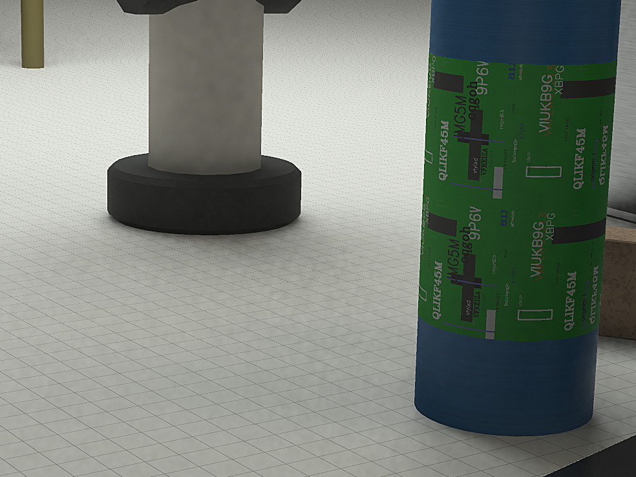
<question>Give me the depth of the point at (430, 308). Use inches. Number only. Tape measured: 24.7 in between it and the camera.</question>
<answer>24.7</answer>
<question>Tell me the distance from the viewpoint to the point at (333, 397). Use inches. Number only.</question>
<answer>26</answer>
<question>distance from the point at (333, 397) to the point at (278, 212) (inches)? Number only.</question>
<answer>13.6</answer>
